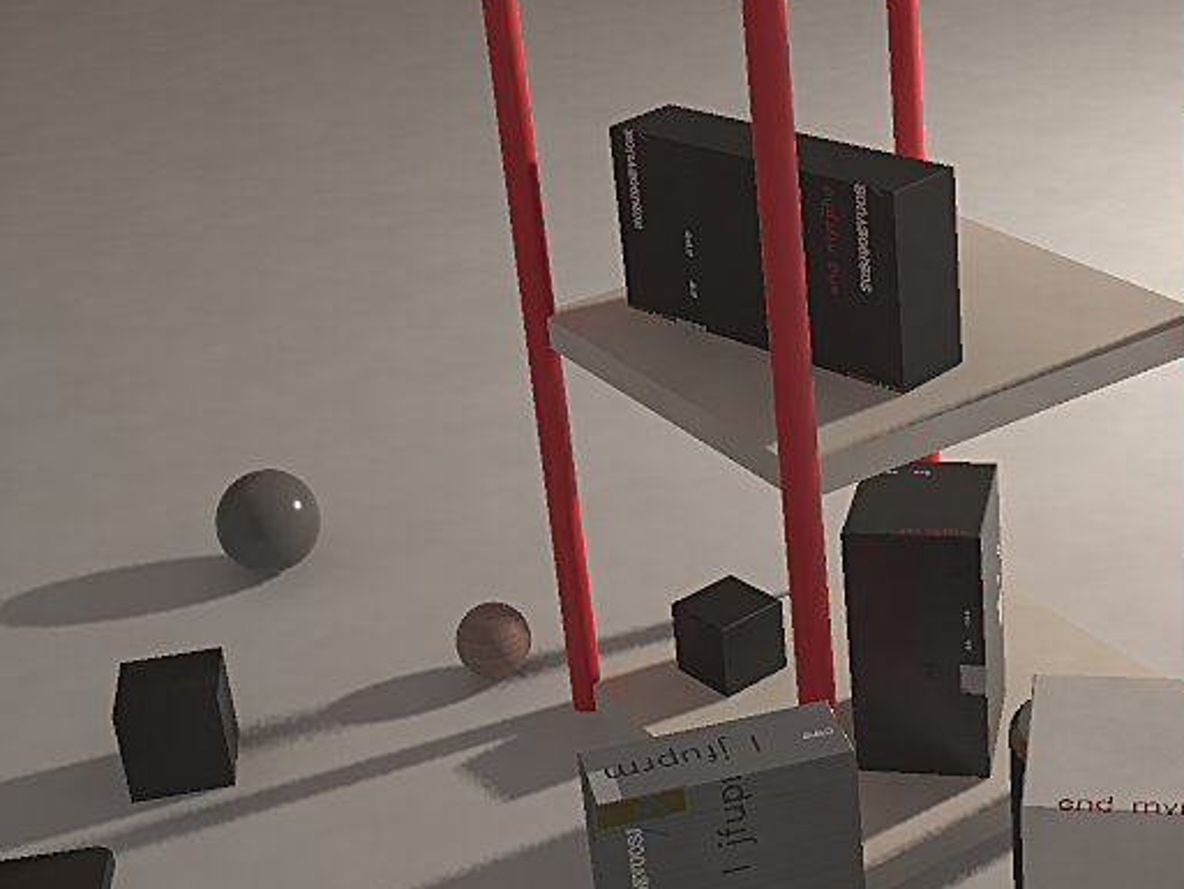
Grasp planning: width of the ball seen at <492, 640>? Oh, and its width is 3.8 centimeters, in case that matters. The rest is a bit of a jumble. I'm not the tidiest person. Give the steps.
True size ≈ 3.8 cm (from the question)
No estimate is needed, so the answer is 3.8 cm.
